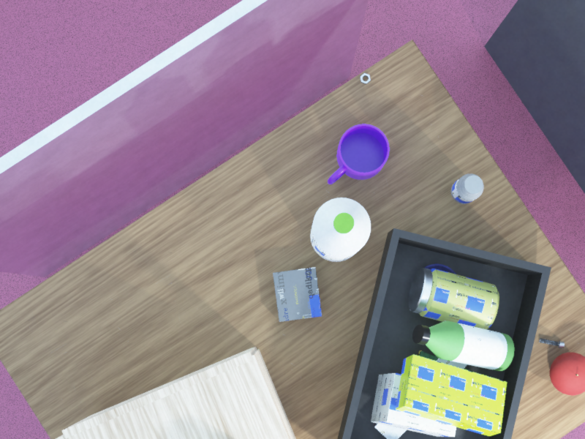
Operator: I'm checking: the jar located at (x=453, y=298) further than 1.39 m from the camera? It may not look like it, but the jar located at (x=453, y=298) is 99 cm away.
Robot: No.
